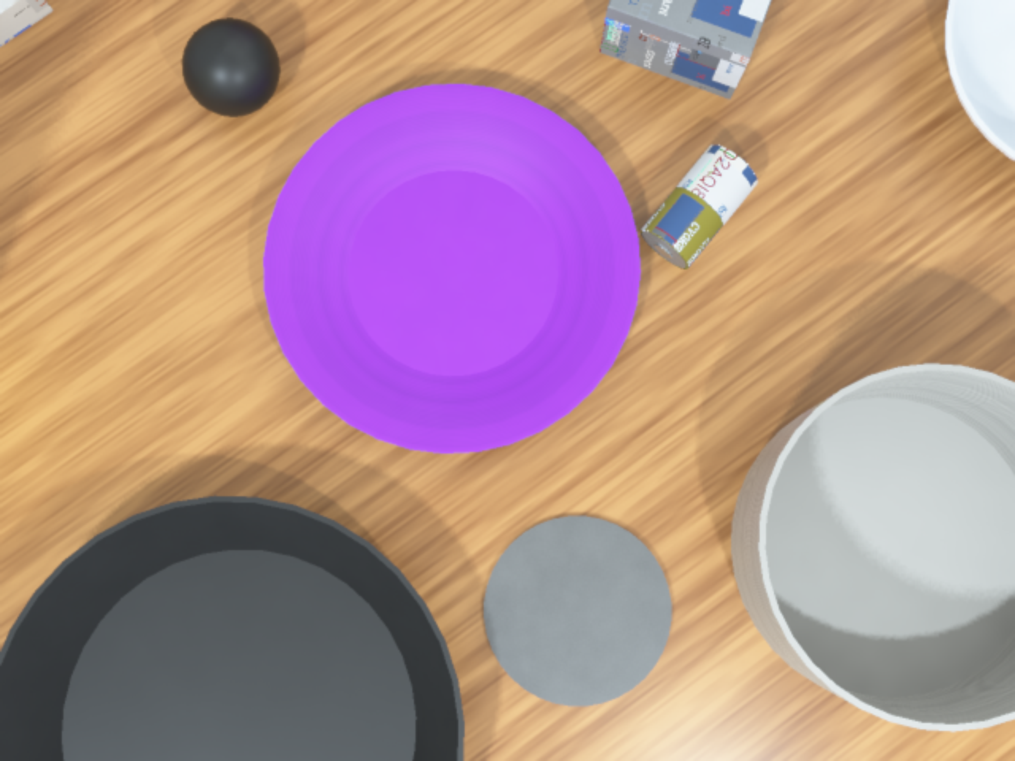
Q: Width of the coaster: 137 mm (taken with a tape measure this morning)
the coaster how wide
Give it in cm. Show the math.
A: Real size ~ 13.7 cm (given)
There's nothing to calculate: the width is 13.7 cm.
